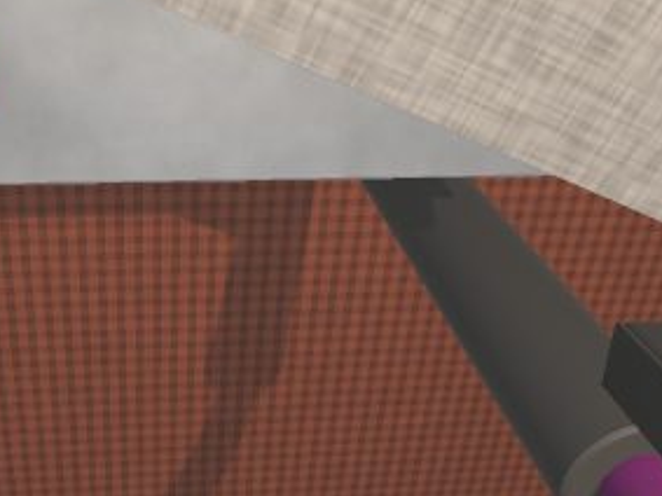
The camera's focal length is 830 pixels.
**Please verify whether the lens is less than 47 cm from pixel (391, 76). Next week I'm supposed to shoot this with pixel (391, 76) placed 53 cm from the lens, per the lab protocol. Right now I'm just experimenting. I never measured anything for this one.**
yes

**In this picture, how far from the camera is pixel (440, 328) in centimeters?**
about 160 cm

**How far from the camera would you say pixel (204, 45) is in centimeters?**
about 35 cm

